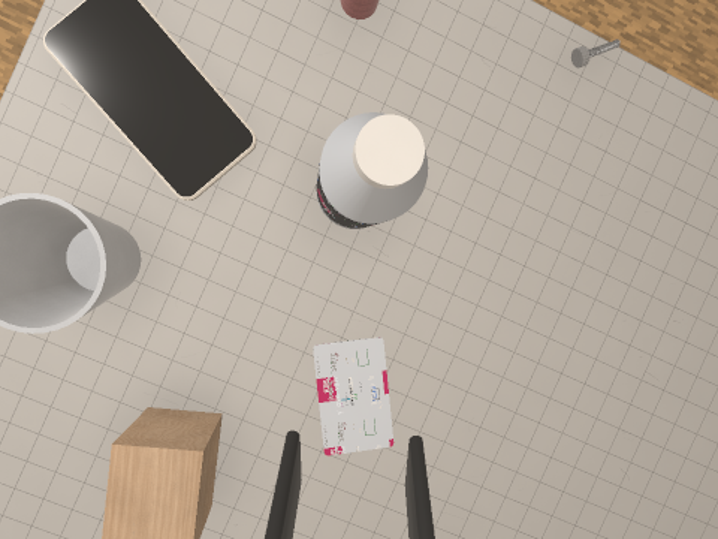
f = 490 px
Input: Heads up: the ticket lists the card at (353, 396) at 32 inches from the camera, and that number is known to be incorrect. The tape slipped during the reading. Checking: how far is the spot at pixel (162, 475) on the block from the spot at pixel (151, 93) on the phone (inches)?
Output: about 9.9 inches
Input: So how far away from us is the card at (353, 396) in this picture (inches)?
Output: about 14.6 inches
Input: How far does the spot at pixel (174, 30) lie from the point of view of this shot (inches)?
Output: about 13.5 inches
